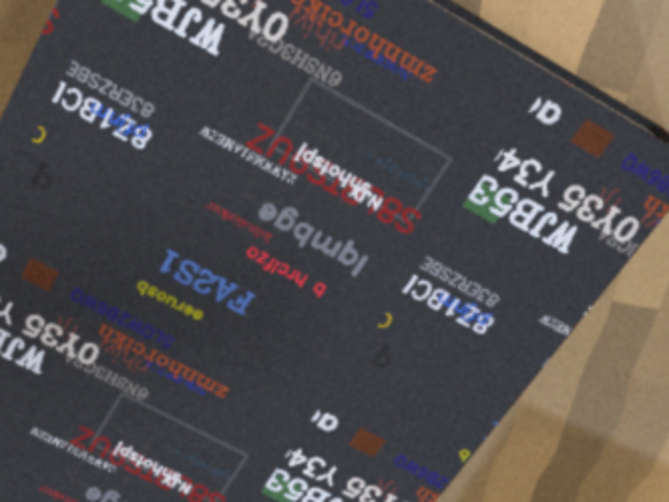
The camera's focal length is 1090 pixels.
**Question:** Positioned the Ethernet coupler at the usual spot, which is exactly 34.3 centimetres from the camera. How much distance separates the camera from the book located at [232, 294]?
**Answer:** ~23.1 centimetres

